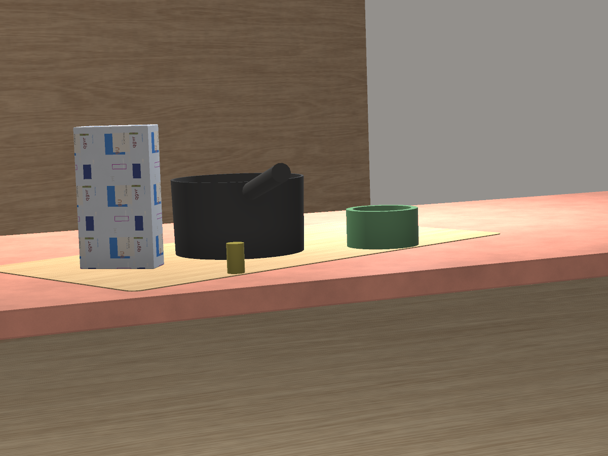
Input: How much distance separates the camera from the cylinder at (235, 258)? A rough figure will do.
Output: 153 cm
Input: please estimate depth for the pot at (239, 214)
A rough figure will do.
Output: 166 cm
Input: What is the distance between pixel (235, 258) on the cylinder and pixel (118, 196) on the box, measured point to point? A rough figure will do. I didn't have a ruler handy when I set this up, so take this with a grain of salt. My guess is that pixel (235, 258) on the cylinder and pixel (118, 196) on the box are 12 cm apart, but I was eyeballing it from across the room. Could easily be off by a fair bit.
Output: 17 cm
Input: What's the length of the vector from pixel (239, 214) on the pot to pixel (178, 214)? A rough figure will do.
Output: 9 cm
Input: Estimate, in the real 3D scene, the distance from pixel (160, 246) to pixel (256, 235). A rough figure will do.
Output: 12 cm
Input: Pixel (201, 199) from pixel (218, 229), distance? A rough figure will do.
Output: 4 cm
